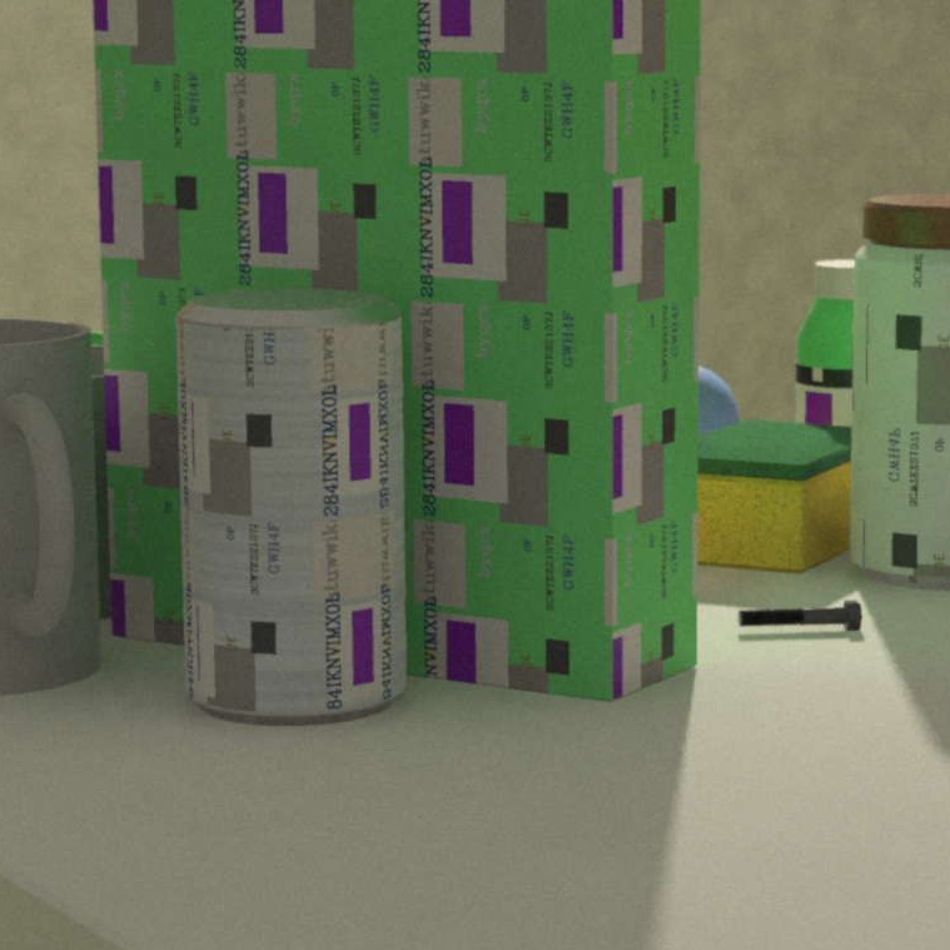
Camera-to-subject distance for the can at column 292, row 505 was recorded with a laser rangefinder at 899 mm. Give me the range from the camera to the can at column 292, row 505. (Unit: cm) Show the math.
Depth = 89.9 cm (given)
Answer: 89.9 cm
